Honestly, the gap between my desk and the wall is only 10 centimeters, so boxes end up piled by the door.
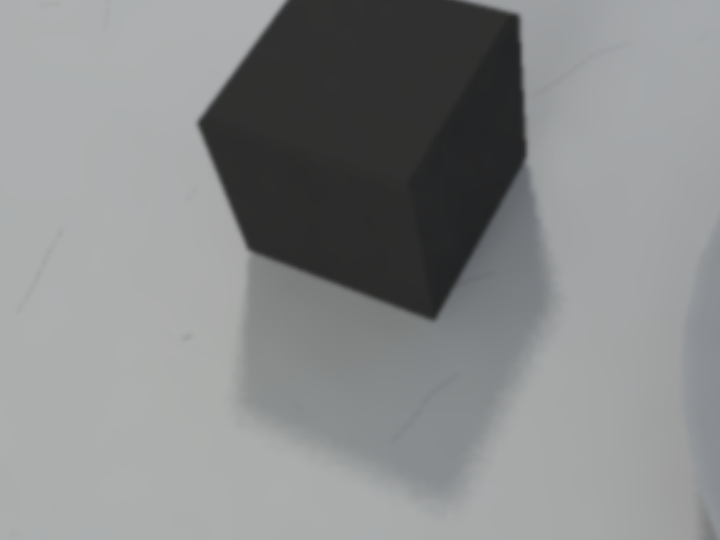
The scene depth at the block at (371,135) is 24.2 centimeters.
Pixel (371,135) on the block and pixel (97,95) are 12.3 centimeters apart.
